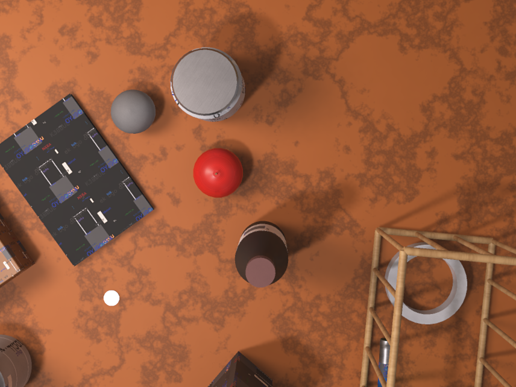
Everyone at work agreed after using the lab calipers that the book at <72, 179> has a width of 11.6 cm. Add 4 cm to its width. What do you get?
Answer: 15.6 cm
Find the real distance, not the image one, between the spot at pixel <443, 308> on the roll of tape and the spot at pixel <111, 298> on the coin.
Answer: 39.1 cm
